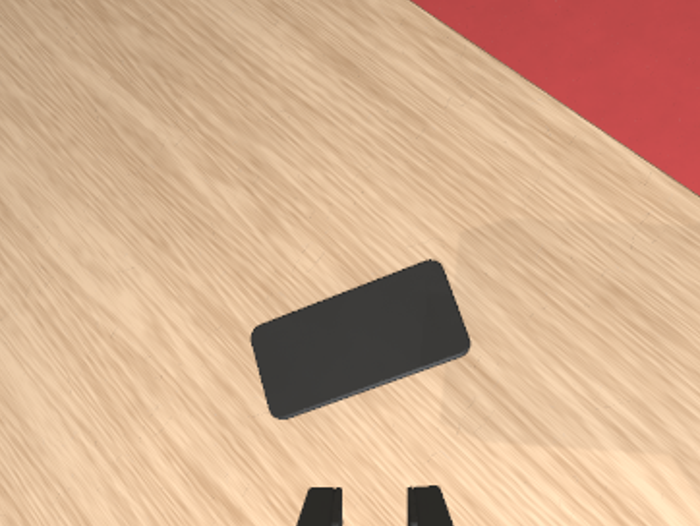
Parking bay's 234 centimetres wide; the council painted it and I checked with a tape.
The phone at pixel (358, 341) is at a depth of 37 centimetres.
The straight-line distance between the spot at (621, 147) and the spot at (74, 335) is 41 centimetres.
